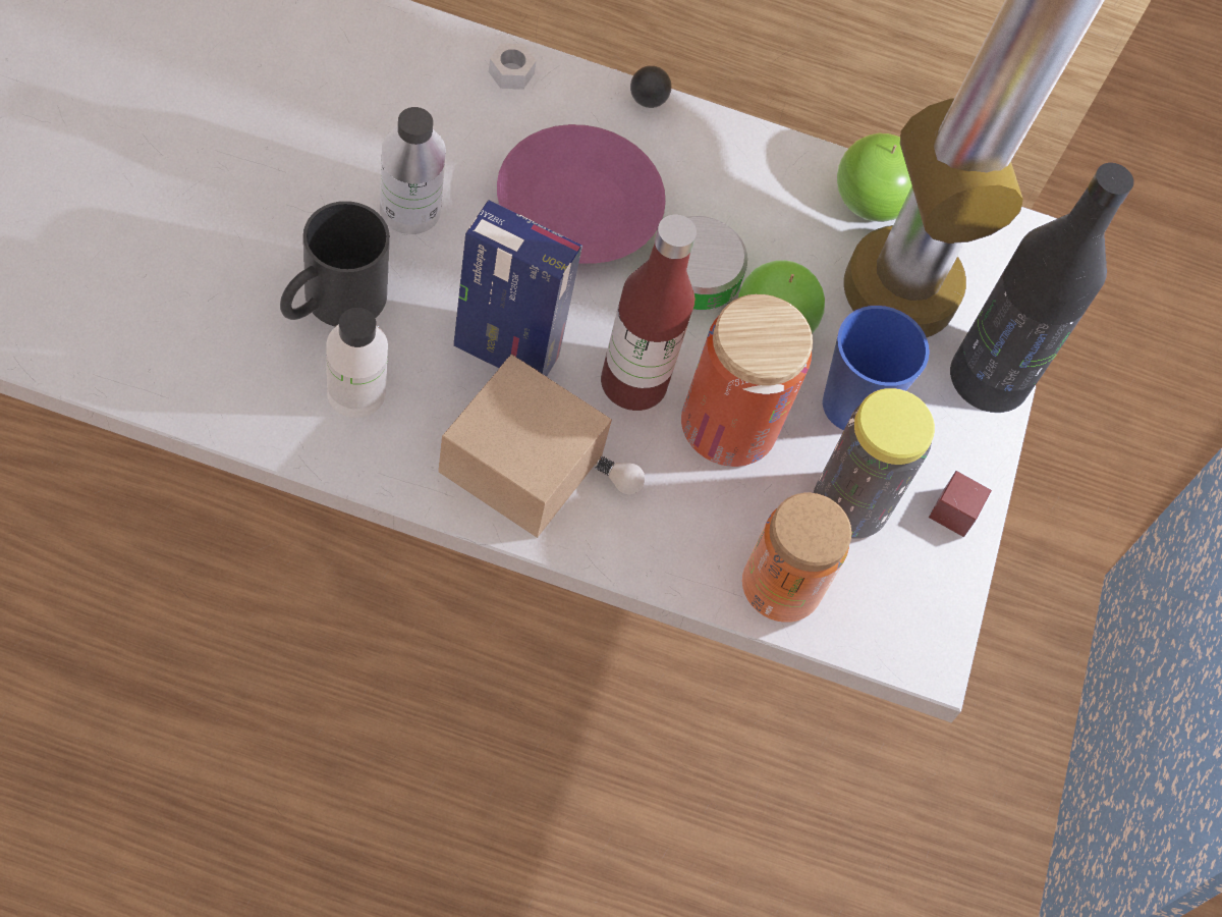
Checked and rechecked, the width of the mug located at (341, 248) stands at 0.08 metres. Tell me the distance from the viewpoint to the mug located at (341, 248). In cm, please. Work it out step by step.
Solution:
True size ≈ 8.0 cm (your figure)
Edges: (303, 257), (387, 270)
Size in pixels = √((387 − 303)² + (270 − 257)²) = 85 px
Focal length ≈ 1800 px
Distance from the camera = focal length × true size / size in pixels = 1800 × 8.0 / 85 = 169.4 cm
